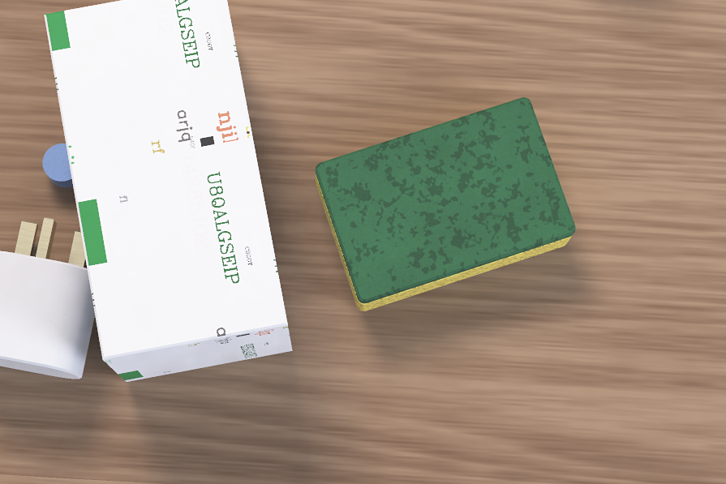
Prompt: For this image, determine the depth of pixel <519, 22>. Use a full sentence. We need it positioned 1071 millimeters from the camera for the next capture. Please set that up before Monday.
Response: The distance between the lens and pixel <519, 22> is 789 millimeters.

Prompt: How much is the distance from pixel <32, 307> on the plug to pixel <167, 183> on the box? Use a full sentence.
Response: The distance from pixel <32, 307> on the plug to pixel <167, 183> on the box is 79 millimeters.

